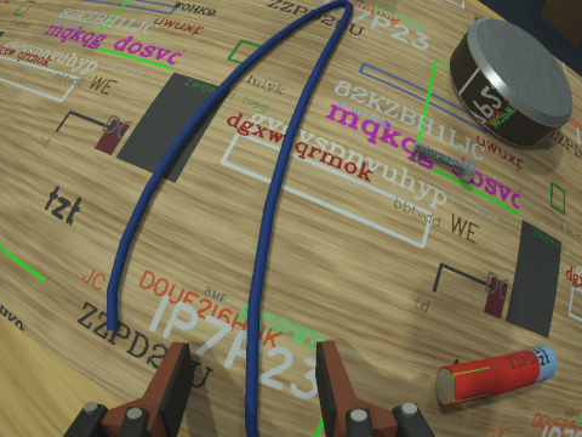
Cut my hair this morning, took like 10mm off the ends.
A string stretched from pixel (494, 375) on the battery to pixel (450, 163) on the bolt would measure 105mm.
